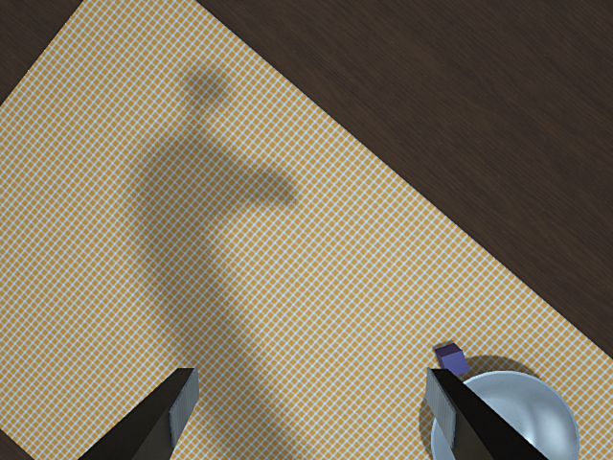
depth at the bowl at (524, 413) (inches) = 17
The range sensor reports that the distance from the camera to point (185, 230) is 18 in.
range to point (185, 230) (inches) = 18
